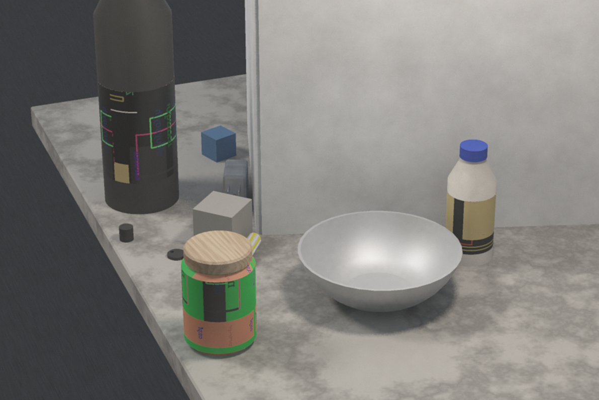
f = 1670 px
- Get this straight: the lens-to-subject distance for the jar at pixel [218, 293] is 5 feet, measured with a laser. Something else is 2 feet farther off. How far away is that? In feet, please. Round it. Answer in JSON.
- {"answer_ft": 7}
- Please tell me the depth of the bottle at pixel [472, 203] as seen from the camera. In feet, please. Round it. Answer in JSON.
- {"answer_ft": 5}
